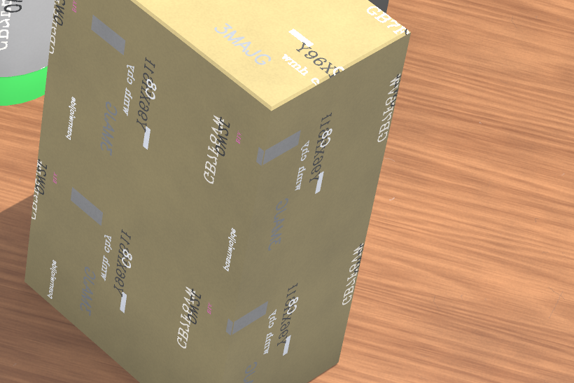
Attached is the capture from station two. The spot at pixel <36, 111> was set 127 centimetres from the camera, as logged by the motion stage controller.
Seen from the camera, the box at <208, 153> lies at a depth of 105.8 centimetres.
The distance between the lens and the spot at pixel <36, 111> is 127 centimetres.
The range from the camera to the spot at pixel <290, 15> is 105.8 centimetres.
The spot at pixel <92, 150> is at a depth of 111.4 centimetres.
